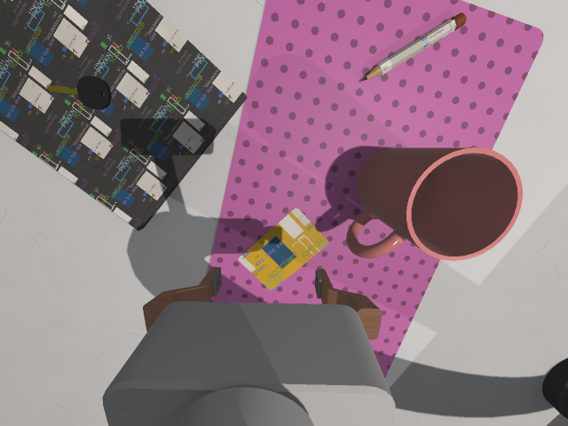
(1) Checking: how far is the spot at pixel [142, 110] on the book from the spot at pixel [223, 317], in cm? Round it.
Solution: About 20 centimeters
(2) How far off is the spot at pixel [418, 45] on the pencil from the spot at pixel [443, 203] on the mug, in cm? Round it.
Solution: About 14 centimeters
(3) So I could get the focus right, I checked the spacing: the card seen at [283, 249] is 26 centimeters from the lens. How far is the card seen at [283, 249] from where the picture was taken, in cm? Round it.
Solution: 26 centimeters
